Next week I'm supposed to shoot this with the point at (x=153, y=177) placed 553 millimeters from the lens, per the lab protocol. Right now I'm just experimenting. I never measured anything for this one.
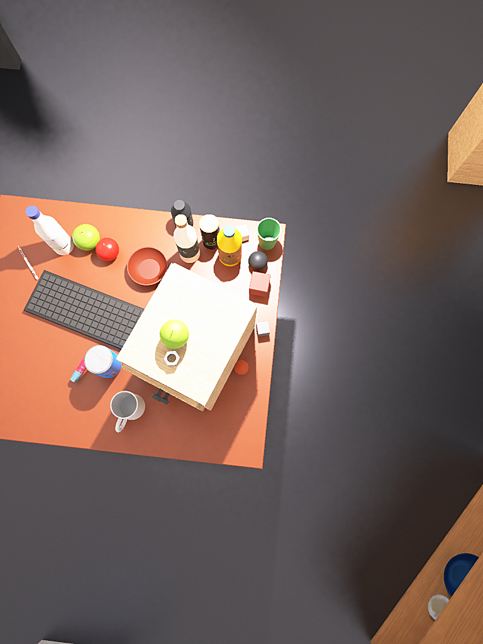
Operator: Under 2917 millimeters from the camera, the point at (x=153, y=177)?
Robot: yes
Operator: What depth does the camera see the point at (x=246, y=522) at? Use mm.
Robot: The point at (x=246, y=522) sits about 2037 millimeters away.
